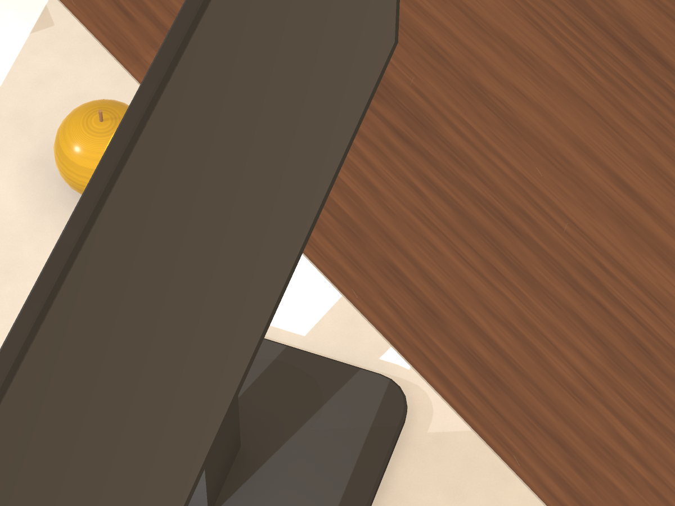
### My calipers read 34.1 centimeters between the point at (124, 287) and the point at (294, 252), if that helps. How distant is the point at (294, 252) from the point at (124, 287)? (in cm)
34.1 centimeters

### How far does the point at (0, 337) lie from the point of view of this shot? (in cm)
152.9 centimeters

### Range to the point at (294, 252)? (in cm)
141.1 centimeters

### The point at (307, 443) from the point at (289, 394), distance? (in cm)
3.8 centimeters

